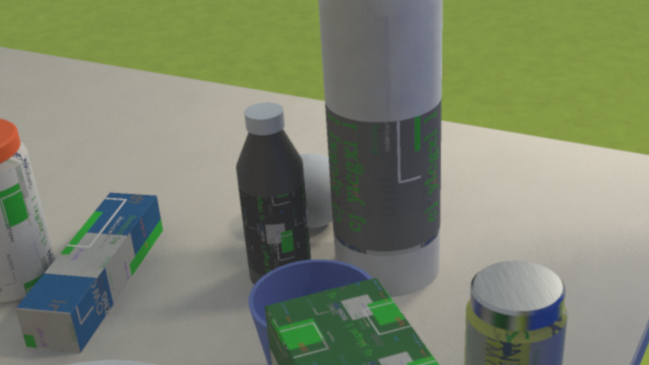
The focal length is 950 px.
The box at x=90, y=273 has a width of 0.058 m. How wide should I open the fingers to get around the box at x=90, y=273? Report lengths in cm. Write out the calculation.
Actual size = 5.8 cm (as stated)
Answer: 5.8 cm
